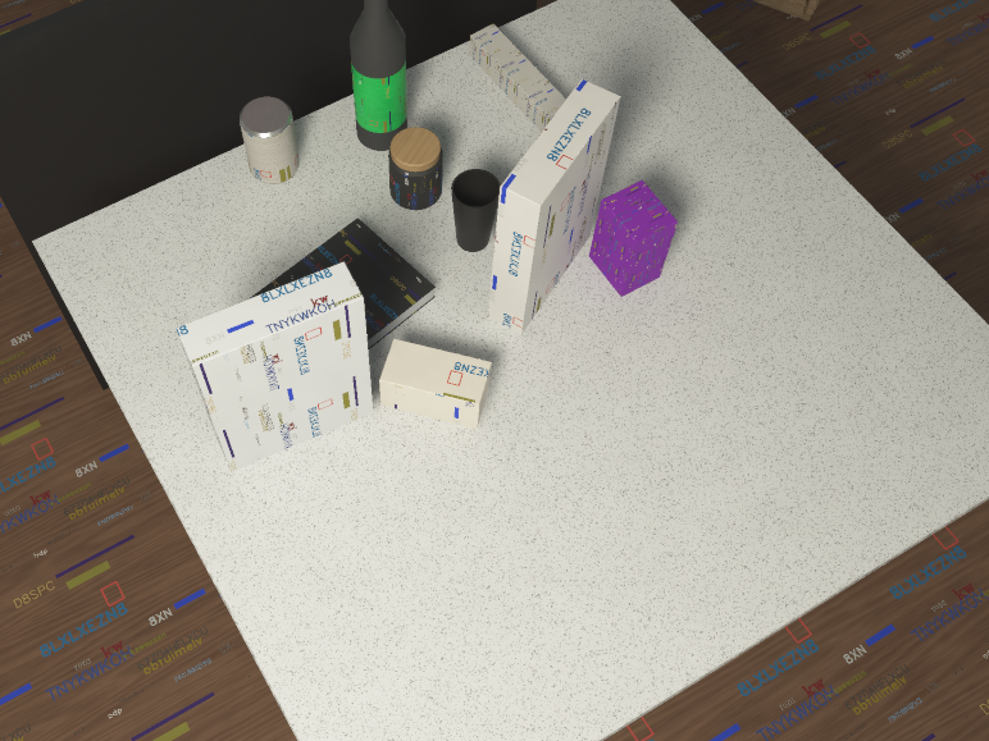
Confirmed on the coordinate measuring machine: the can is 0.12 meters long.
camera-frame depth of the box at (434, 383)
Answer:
About 1.4 meters
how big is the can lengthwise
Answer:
0.12 meters
